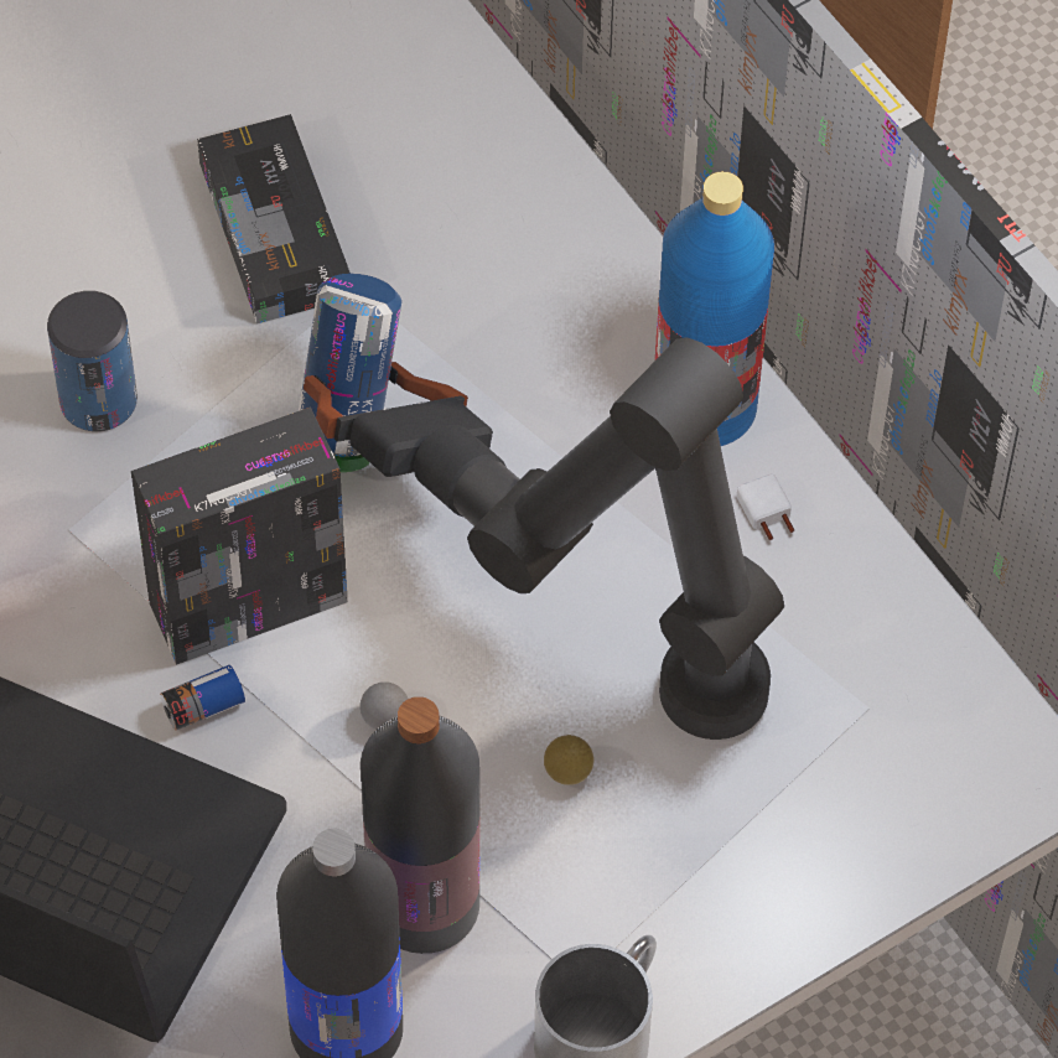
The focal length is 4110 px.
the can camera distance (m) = 3.36
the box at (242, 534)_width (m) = 0.17
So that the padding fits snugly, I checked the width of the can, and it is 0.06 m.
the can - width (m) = 0.06
